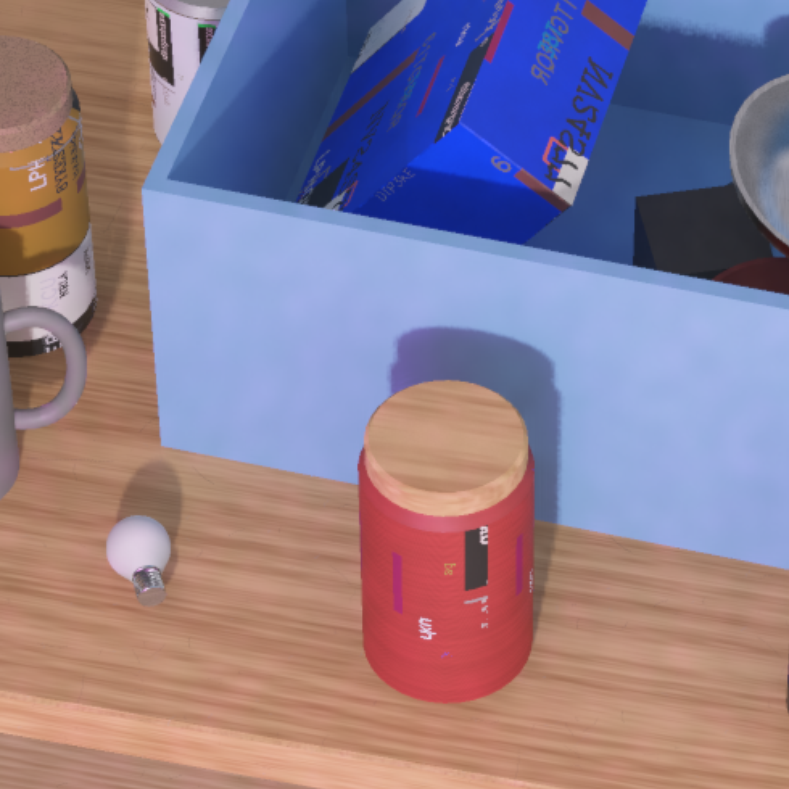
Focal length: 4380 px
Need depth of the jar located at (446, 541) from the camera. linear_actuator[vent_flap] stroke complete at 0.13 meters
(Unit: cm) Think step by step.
Physical size ≈ 7.6 cm
Edges: (361, 541), (533, 541)
Size in the image = 533 - 361 = 172 px
Distance from the camera = focal length * physical size / size in the image = 4380 * 7.6 / 172 = 193.5 cm
